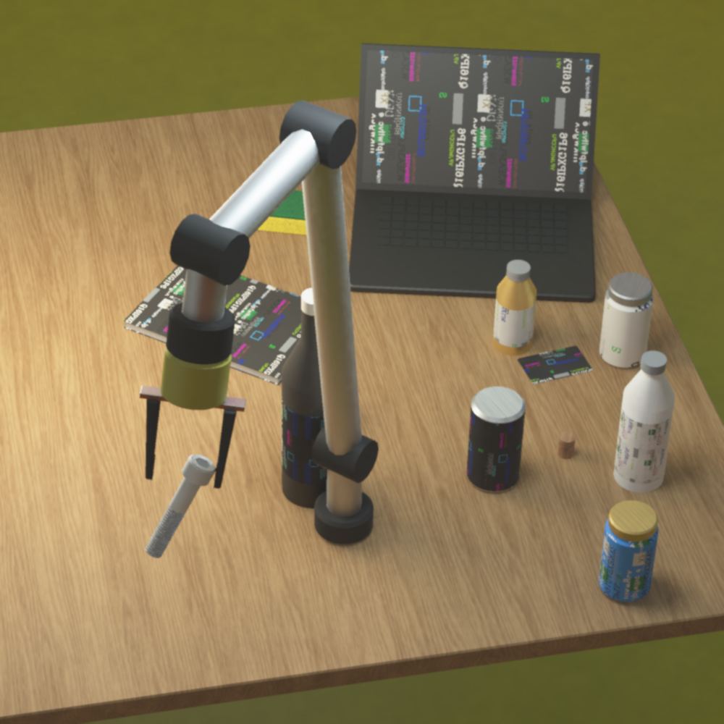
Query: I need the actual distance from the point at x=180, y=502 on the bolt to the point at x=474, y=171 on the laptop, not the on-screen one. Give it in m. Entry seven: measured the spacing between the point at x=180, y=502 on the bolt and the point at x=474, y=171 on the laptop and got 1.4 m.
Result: 1.4
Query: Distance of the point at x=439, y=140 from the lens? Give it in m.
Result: 4.39
